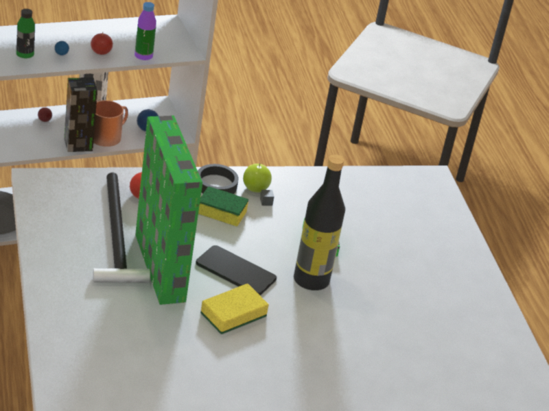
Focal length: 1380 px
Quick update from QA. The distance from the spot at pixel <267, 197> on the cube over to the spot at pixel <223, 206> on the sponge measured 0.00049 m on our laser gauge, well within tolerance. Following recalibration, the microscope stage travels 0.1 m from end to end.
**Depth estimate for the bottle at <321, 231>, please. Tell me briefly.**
Maybe 2.71 m.

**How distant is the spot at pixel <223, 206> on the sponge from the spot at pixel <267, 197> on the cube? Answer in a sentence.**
About 0.12 m, going by the photo. Is 0.00049 m a typo?

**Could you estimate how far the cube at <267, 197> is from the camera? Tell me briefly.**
About 2.99 m.

